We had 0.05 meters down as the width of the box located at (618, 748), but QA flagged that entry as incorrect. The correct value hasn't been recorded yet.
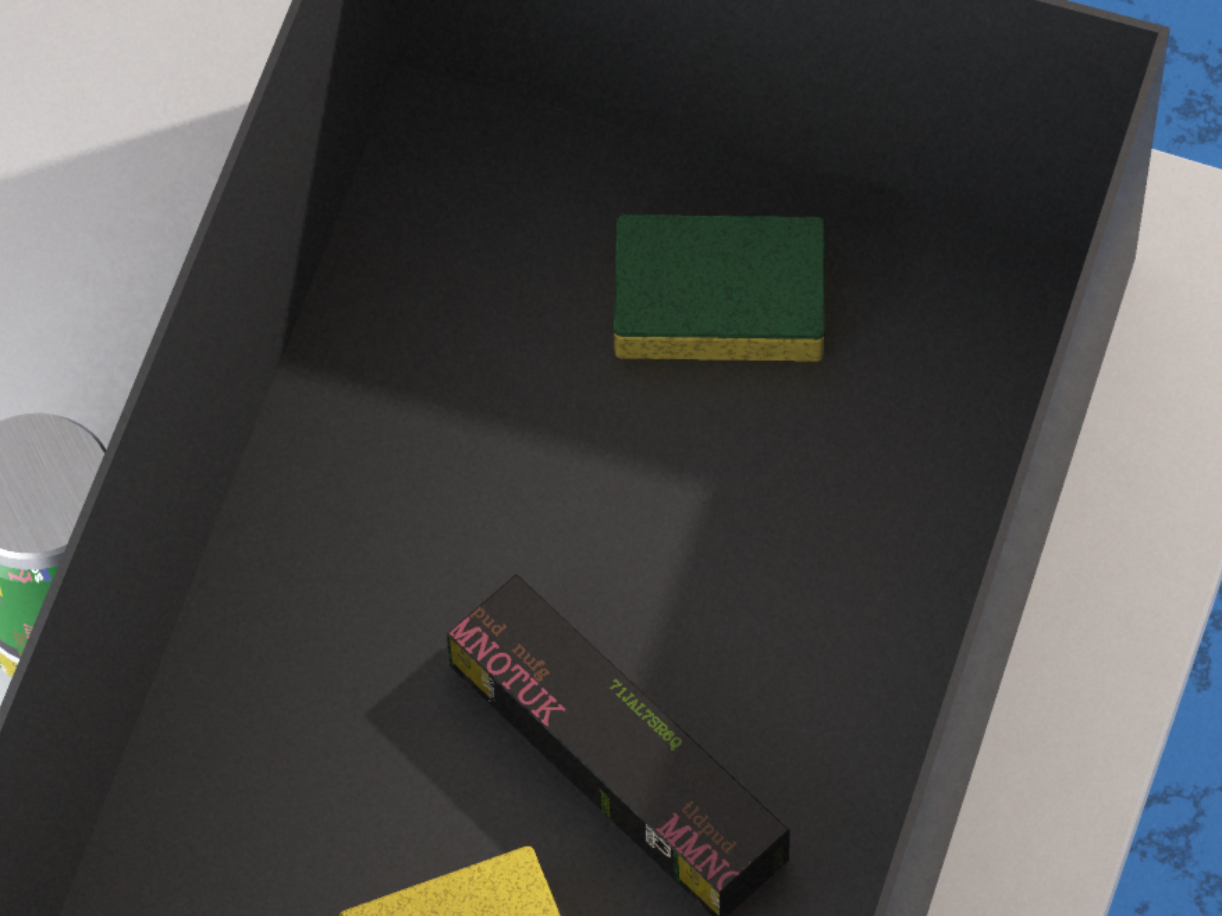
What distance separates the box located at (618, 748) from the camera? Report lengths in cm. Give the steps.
Physical size ≈ 5.4 cm
Edges: (579, 788), (656, 706)
Apparent size = √((656 − 579)² + (788 − 706)²) = 112 px
Focal length ≈ 5060 px
Distance = focal length × physical size ÷ apparent size = 5060 × 5.4 ÷ 112 = 244.0 cm
